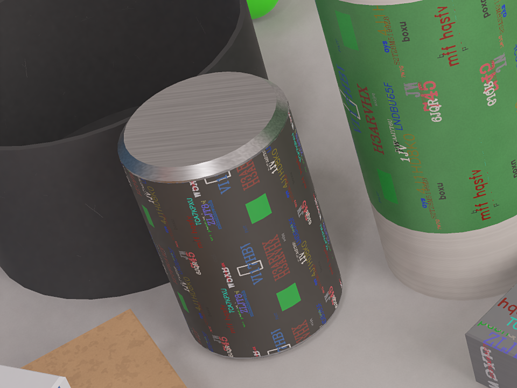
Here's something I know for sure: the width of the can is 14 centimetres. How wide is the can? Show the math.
True size = 14.0 cm, as given
So the width is 14.0 cm.
